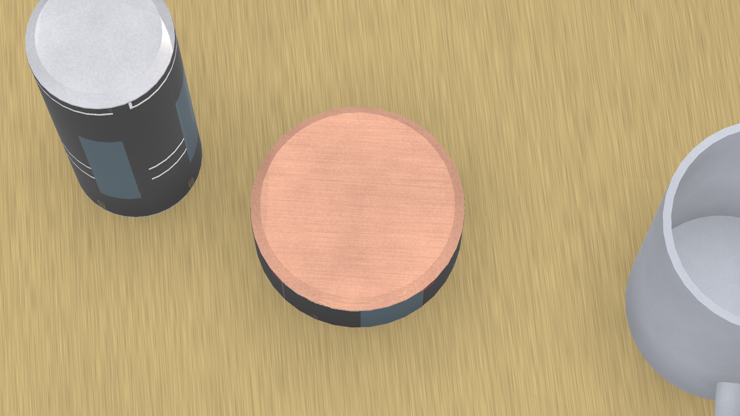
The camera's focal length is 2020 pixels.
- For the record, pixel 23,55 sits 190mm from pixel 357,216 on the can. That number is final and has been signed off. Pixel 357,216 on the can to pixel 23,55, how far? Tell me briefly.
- According to the information above, 190mm.
